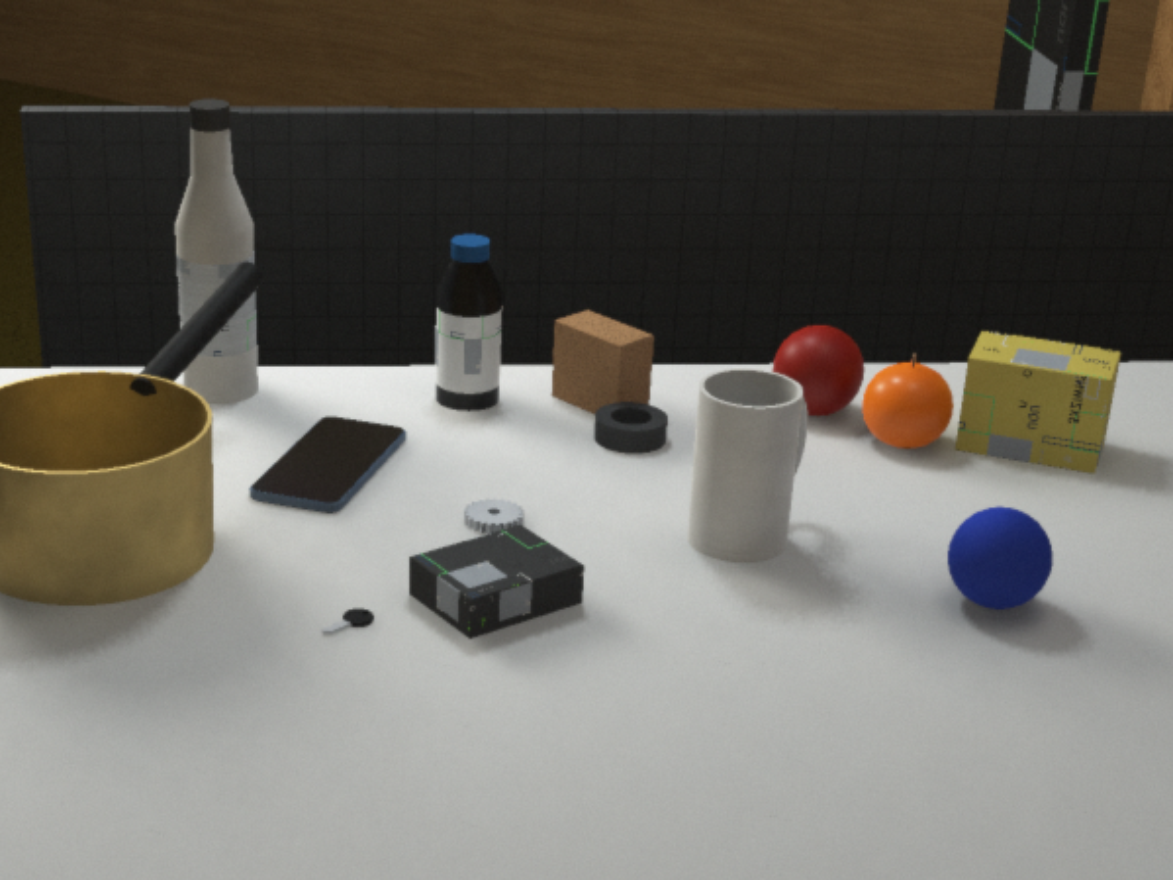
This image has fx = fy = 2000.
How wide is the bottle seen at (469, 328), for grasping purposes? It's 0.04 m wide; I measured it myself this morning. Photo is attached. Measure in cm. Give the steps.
True size ≈ 4.0 cm (given)
No estimate is needed, so the answer is 4.0 cm.
